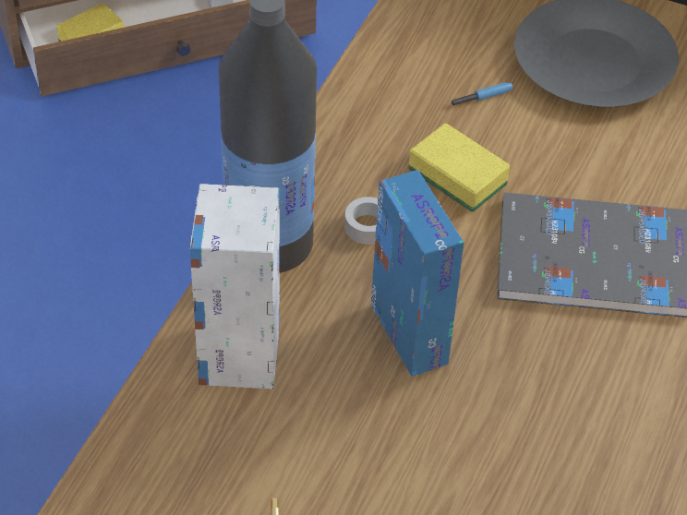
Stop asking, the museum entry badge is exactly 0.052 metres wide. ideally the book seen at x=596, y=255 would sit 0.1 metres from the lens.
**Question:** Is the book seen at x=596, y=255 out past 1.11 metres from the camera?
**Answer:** Yep.

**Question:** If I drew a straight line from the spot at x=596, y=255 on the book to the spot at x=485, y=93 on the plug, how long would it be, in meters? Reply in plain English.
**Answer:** About 0.25 metres.

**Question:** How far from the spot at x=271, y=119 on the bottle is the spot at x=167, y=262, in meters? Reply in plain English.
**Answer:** My estimate is 1.44 metres.

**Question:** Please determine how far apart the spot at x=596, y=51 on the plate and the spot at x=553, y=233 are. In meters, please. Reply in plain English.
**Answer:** It's about 0.29 metres.

